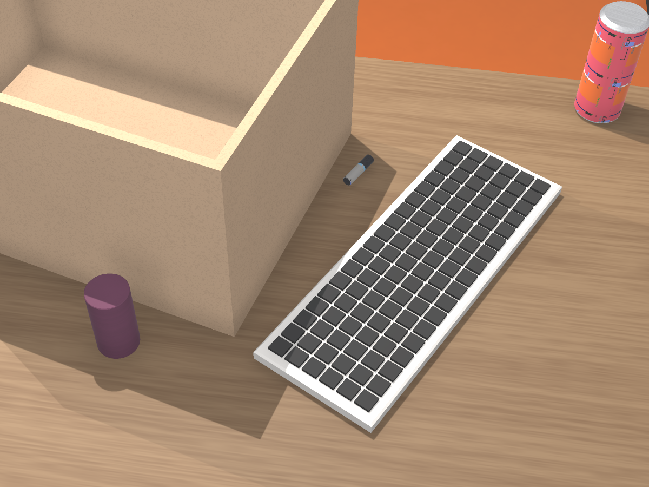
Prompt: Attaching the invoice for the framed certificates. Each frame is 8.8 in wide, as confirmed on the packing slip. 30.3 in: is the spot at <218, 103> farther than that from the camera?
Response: Yes

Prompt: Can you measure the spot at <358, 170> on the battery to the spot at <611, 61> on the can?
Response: 11.6 in

